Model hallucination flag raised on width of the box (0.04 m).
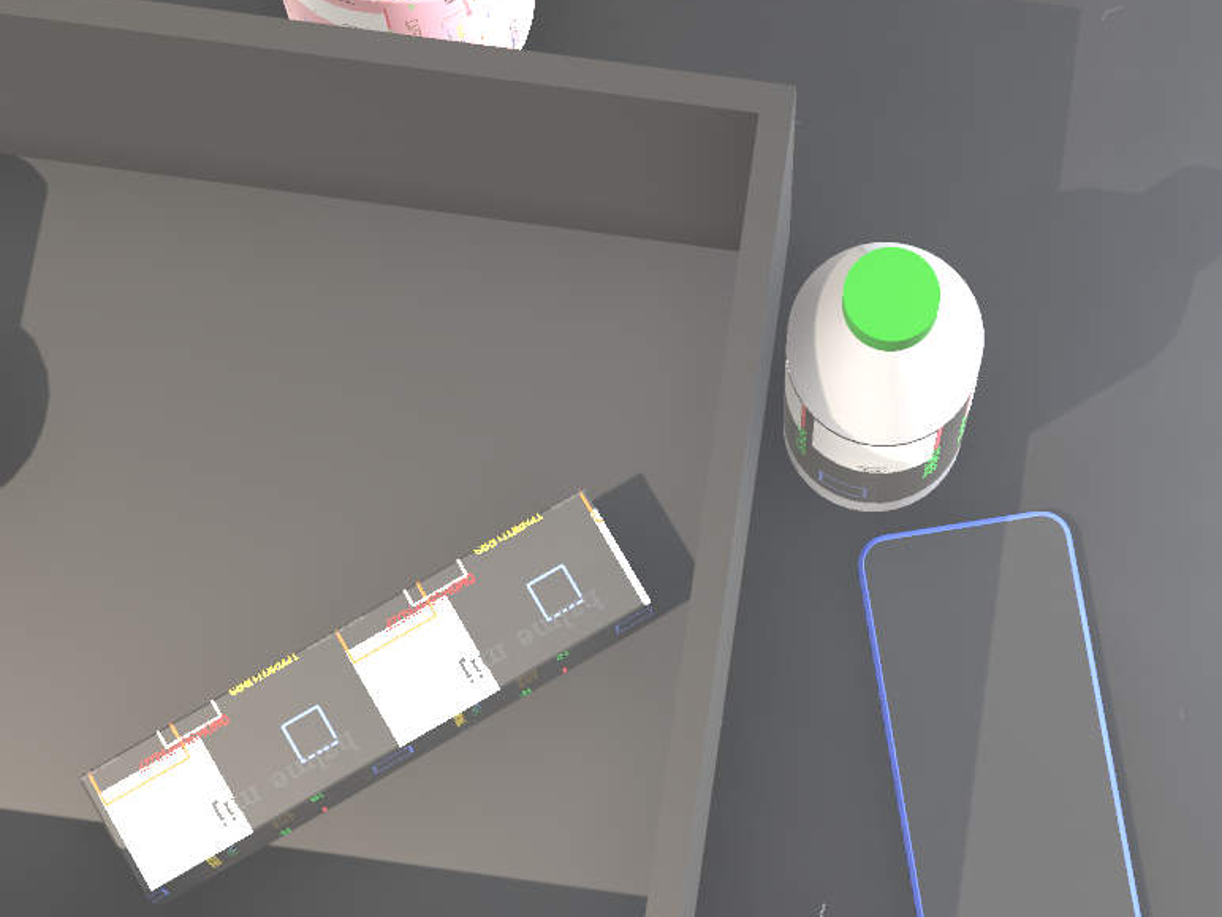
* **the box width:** 0.05 m
